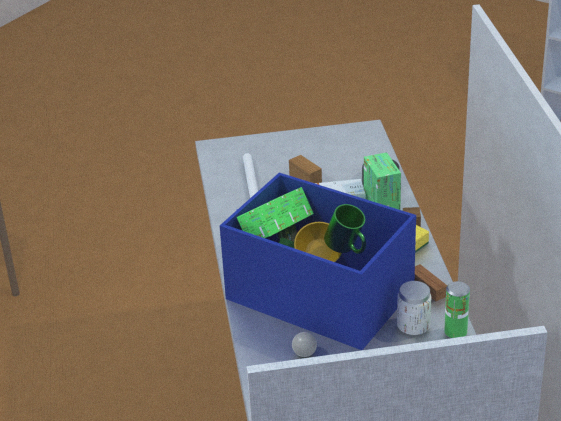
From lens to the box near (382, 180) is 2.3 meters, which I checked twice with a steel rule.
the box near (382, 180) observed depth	2.3 meters
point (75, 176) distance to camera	3.82 meters
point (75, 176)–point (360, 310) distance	1.98 meters
